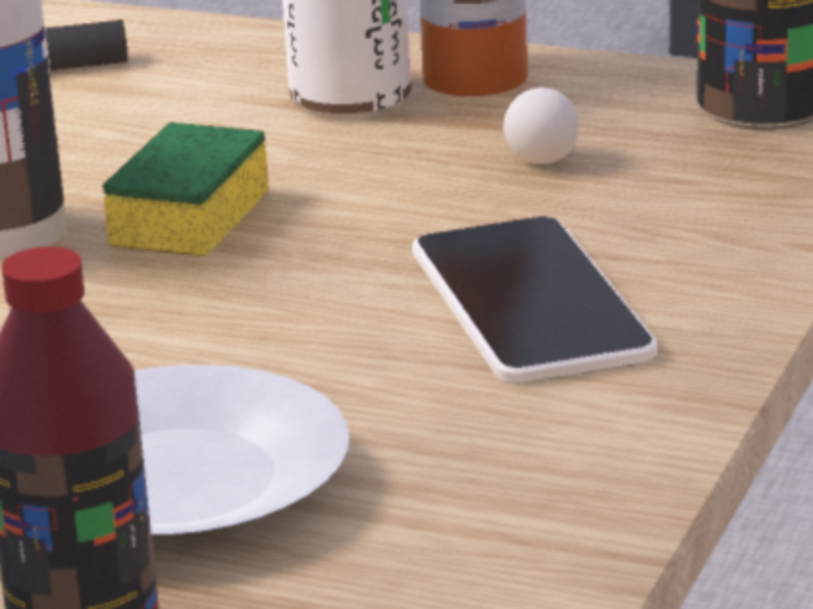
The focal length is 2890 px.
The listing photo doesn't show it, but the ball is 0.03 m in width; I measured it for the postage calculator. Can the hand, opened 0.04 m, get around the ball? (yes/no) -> yes
